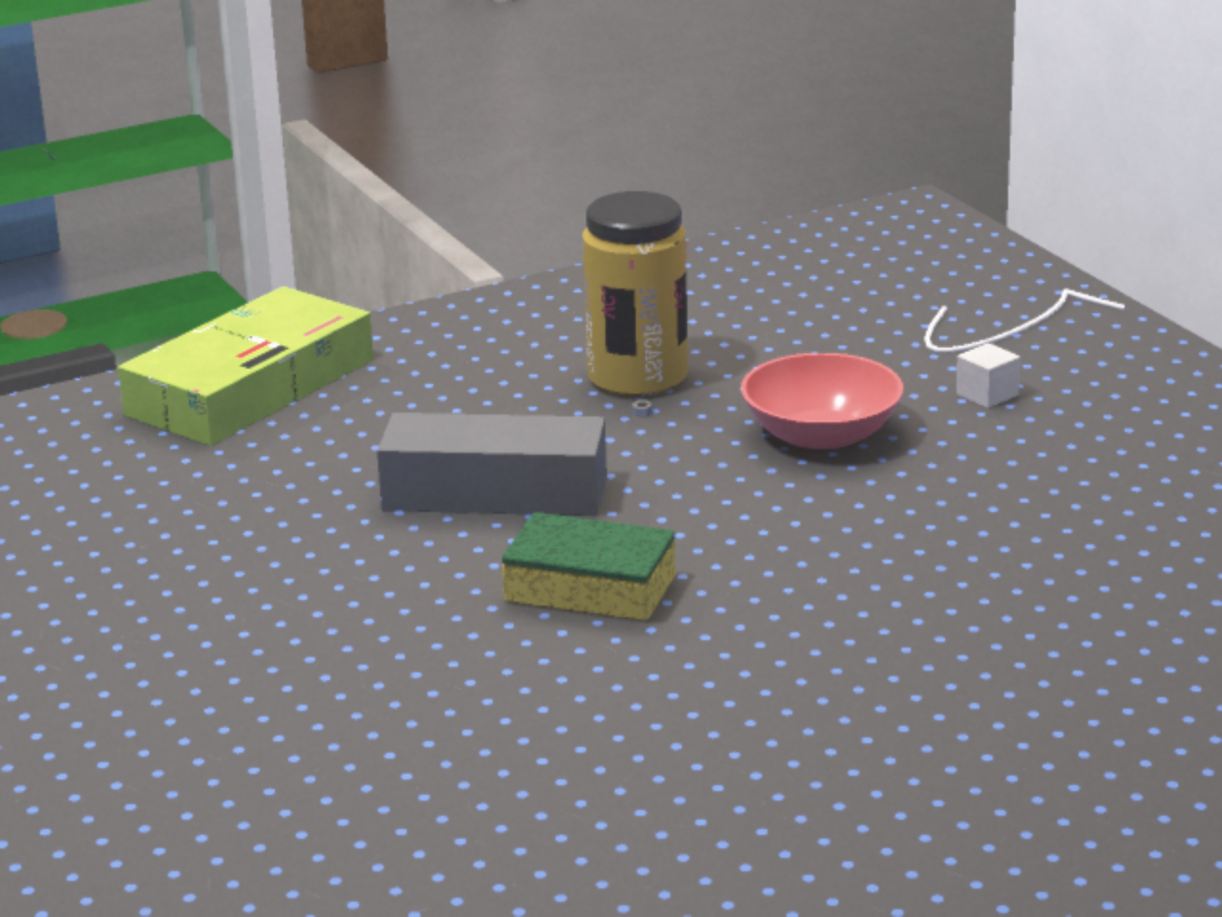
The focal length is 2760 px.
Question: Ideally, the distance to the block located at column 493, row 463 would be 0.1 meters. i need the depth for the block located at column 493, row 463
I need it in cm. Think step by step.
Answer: Real size ~ 6.9 cm
Opposite edges: (490, 513), (492, 415)
Size in the image = sqrt((492 - 490)**2 + (513 - 415)**2) = 98 px
Distance = focal length * real size / size in the image = 2760 * 6.9 / 98 = 194.3 cm
